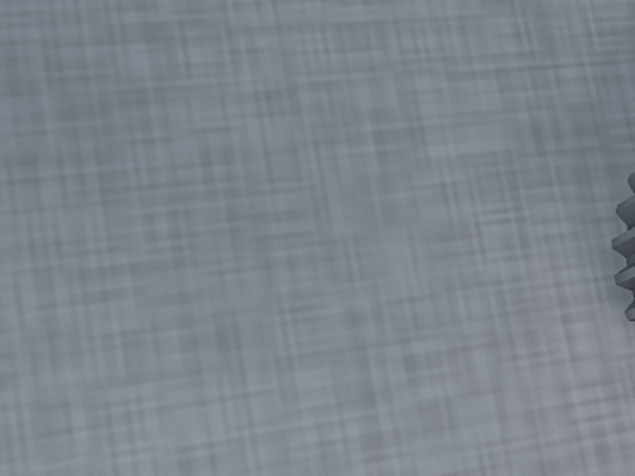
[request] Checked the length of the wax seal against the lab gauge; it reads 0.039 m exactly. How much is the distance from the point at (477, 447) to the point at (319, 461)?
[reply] Looks like 0.02 m.
